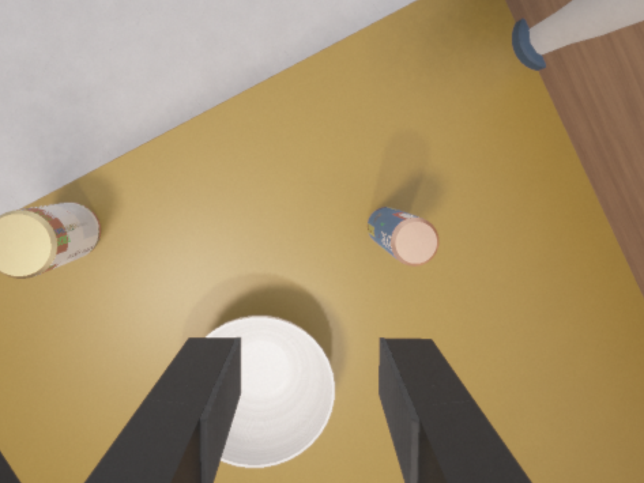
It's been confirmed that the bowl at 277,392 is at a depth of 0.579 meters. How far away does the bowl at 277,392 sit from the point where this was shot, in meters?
0.579 meters
